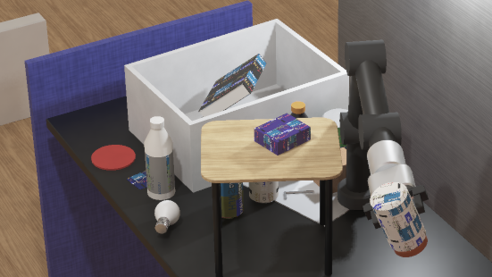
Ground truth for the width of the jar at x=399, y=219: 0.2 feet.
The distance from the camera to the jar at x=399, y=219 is 8.3 feet.
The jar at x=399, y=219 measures 0.2 feet across.
